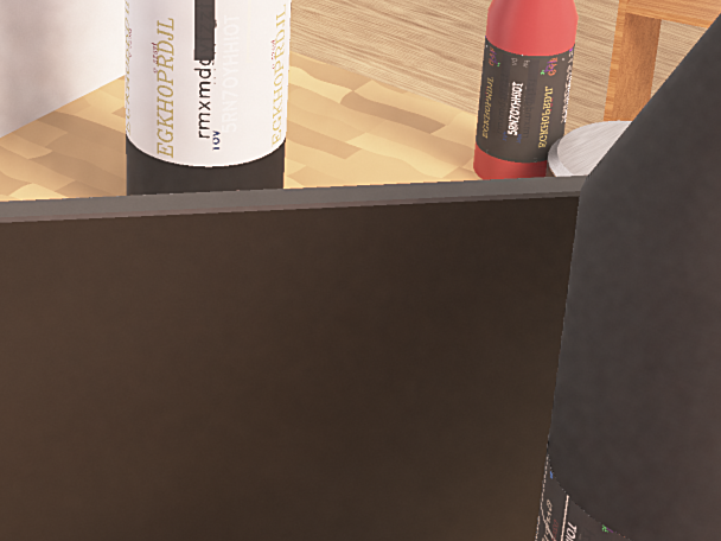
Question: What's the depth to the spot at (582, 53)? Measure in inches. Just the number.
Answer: 113.7

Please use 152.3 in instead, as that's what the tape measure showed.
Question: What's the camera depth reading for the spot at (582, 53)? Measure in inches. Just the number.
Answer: 152.3

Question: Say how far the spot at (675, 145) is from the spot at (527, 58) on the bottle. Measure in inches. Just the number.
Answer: 26

